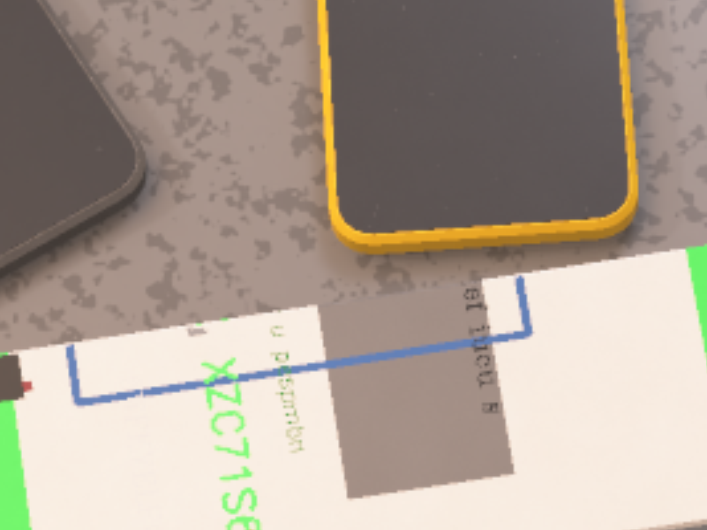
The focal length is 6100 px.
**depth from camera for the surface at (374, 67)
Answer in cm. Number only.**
138.4

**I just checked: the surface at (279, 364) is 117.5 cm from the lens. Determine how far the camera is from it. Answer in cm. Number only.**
117.5

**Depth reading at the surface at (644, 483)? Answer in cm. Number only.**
116.1

